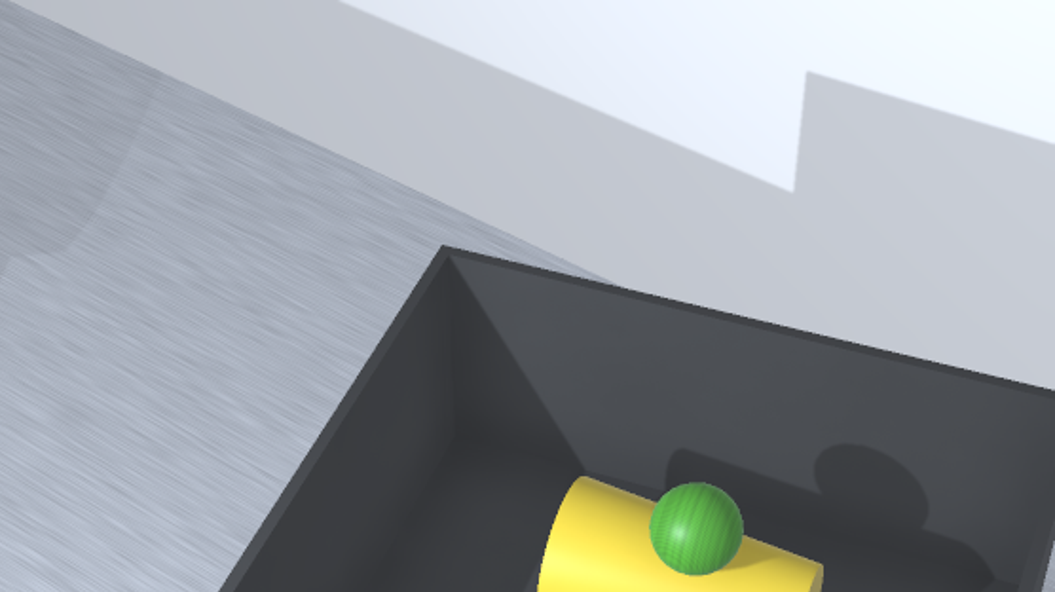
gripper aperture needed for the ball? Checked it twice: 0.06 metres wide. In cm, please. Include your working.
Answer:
Actual span = 6.0 cm (as stated)
Answer: 6.0 cm
